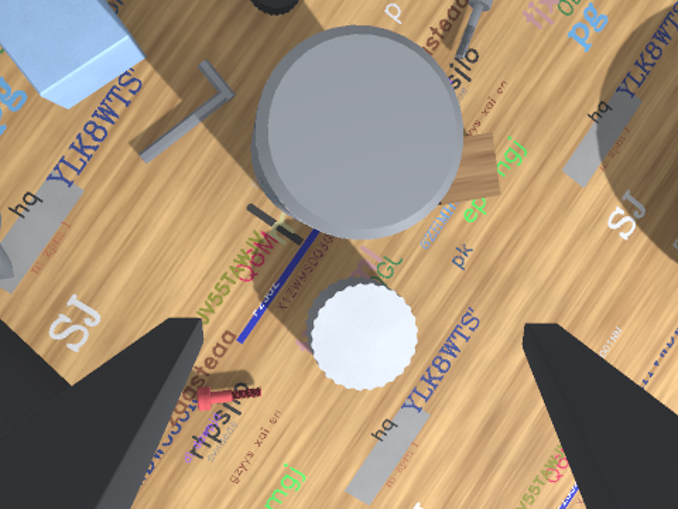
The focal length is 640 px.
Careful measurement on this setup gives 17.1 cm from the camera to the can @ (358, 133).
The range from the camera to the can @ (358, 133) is 17.1 cm.
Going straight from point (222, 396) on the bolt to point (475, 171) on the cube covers 13.1 cm.
